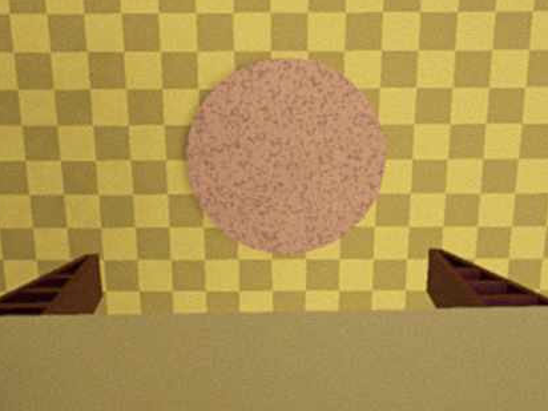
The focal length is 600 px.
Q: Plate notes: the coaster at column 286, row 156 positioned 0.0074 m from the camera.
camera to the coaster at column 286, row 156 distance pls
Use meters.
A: I think there's been a mix-up: it looks like 0.28 m, not 0.0074 m.
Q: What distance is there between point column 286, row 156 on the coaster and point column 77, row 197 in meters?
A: Close to 0.102 m.
